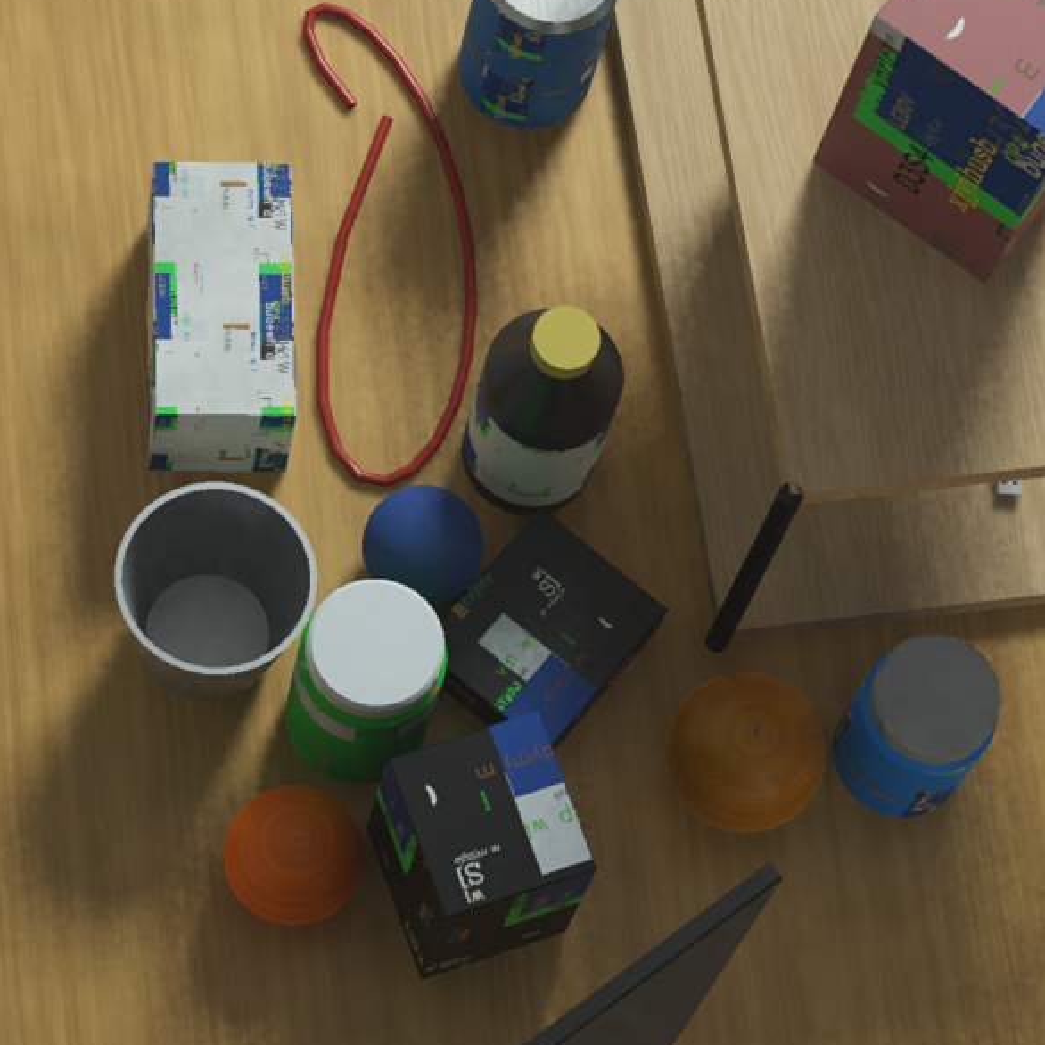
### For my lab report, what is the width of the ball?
0.06 meters

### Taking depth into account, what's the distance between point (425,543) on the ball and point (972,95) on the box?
0.38 meters

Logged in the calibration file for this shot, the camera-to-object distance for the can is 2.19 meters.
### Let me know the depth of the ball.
2.17 meters

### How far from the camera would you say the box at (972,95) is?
1.94 meters

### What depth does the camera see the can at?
2.19 meters

